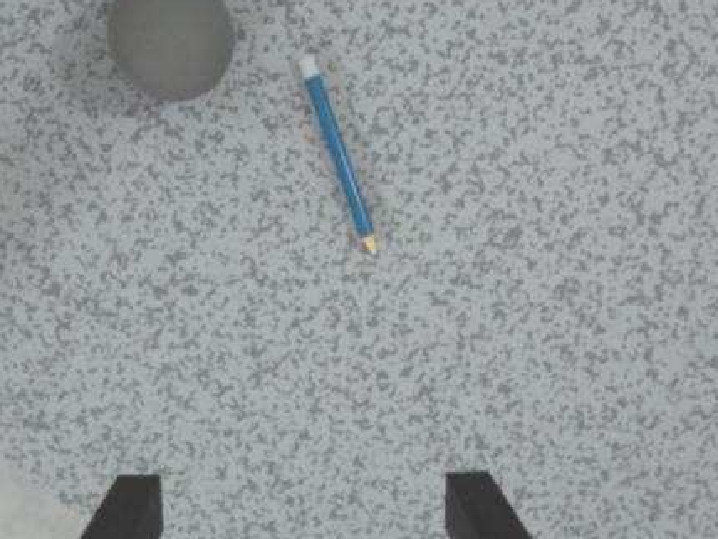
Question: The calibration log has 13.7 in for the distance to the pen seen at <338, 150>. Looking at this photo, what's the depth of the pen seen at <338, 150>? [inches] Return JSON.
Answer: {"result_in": 13.7}

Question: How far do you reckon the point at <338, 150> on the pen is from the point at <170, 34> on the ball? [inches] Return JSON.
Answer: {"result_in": 4.6}

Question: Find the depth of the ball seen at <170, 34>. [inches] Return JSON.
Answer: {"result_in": 10.8}

